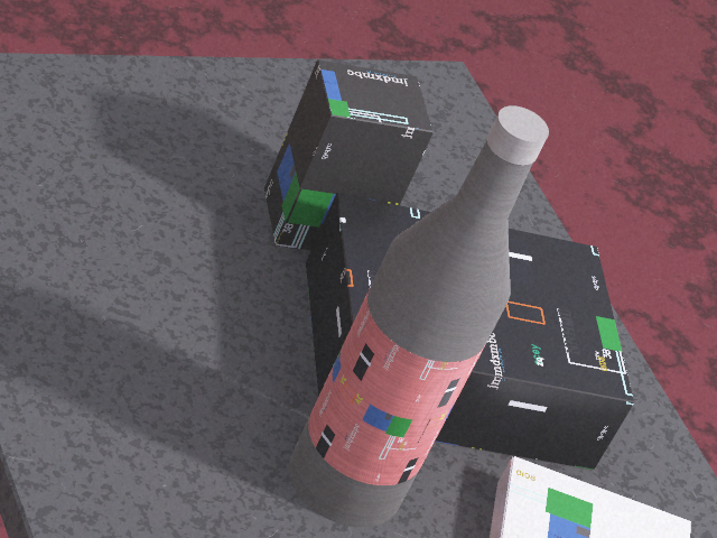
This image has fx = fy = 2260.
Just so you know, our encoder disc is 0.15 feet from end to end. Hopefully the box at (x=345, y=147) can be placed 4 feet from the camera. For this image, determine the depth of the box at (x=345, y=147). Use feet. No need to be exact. 5
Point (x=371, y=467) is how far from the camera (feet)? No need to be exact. 4
